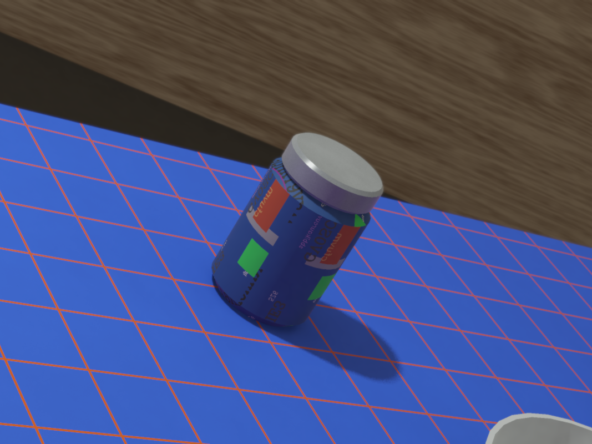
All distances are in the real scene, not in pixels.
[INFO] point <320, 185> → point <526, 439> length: 6.6 inches.
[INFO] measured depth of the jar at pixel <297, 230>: 32.3 inches.
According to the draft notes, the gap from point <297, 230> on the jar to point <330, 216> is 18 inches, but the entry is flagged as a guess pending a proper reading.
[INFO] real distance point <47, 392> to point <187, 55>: 113.7 inches.
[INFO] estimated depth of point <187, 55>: 139.4 inches.
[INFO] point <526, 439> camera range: 31.7 inches.
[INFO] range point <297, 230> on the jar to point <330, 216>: 0.8 inches.
